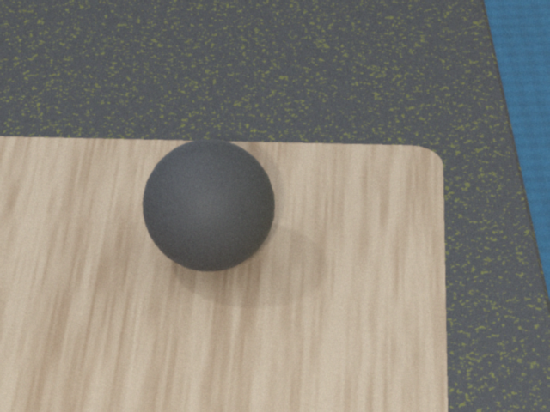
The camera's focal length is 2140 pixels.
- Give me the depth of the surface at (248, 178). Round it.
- Approximately 35 in.
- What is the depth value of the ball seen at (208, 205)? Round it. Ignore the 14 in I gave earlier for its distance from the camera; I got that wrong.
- 35 in from the camera.
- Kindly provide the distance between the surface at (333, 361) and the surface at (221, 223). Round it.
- My estimate is 3 in.
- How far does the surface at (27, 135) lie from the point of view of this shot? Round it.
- The depth is 40 in.
